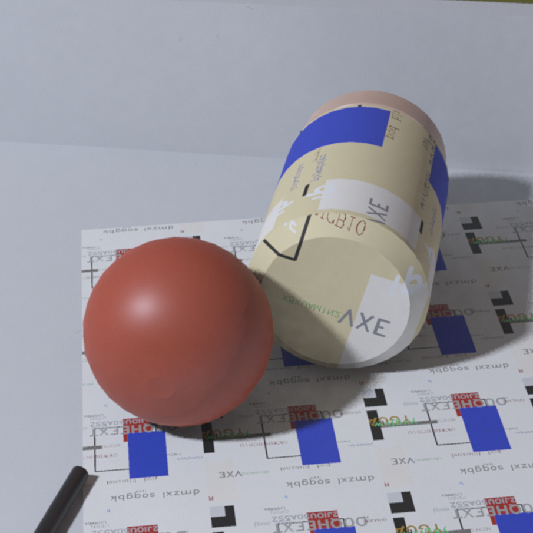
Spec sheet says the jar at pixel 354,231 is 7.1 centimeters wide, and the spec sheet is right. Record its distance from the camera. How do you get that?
Actual span ~ 7.1 cm (your figure)
Edge pixels: (267, 214), (438, 243)
Span in the image = sqrt((438 - 267)**2 + (243 - 214)**2) = 173 px
Focal length ~ 1710 px
Distance from the camera = focal length * actual span / span in the image = 1710 * 7.1 / 173 = 70.2 cm
